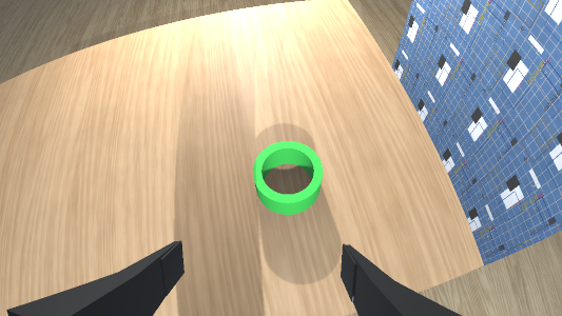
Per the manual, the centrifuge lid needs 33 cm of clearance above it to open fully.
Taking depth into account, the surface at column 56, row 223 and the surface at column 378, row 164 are 59.1 cm apart.
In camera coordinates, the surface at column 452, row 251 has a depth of 41.4 cm.
